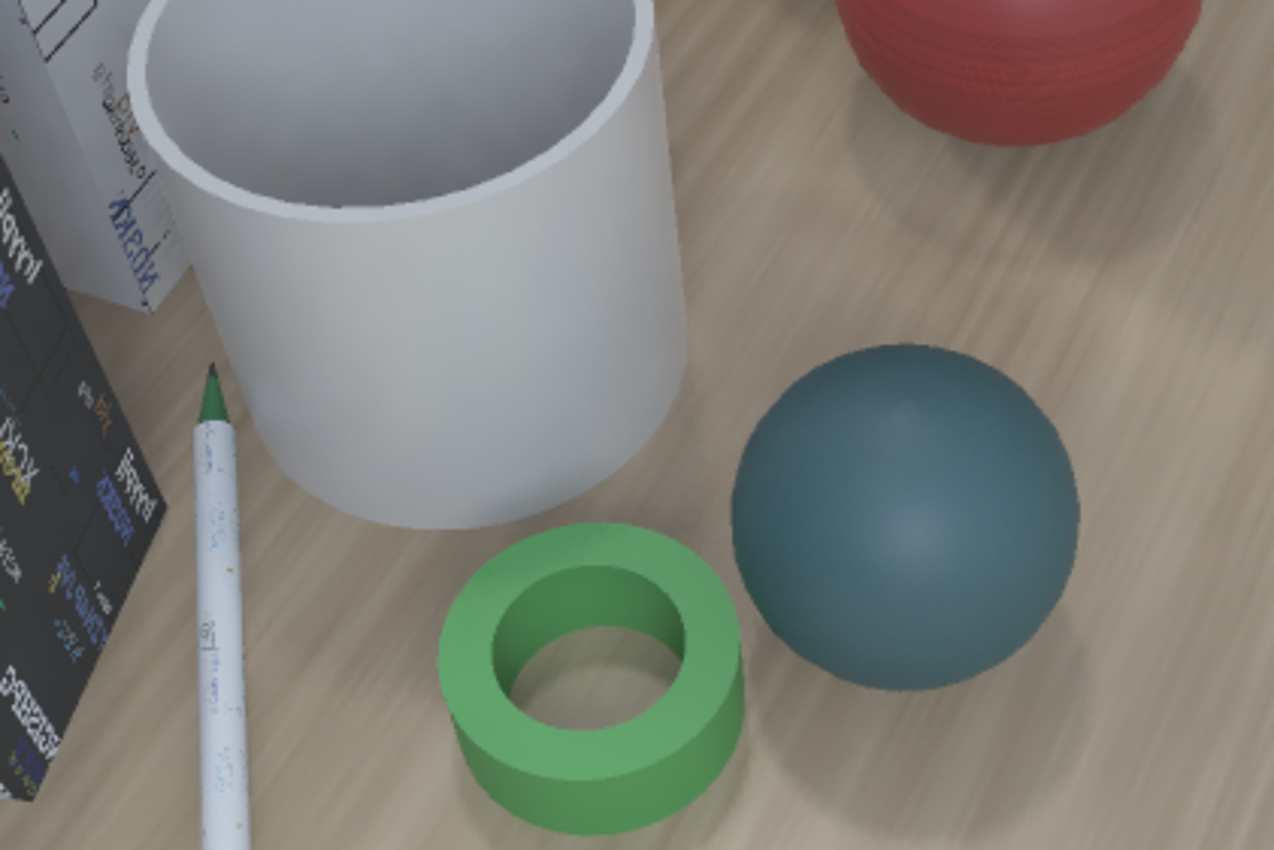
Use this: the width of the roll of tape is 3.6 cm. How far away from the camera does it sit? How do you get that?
Real size ≈ 3.6 cm (as stated)
Endpoints: (440, 679), (742, 679)
Size in pixels = 742 - 440 = 302 px
Focal length ≈ 1990 px
Distance from the camera = focal length · real size / size in pixels = 1990 · 3.6 / 302 = 23.7 cm
